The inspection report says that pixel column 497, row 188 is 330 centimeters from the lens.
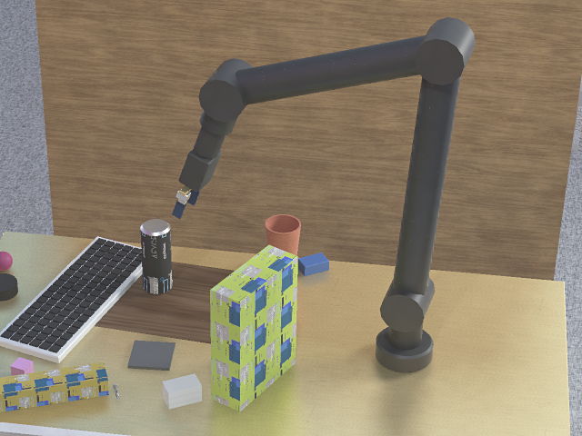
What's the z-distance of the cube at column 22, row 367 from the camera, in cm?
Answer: 266
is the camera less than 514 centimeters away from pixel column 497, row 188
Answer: Yes.
